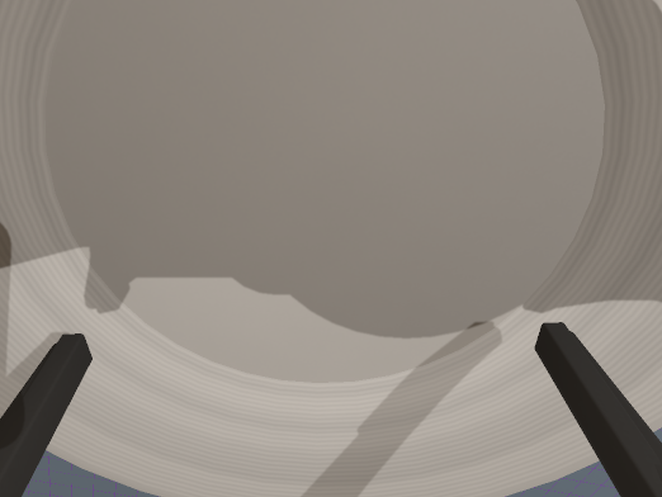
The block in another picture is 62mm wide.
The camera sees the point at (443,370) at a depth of 136mm.
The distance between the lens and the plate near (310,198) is 107mm.
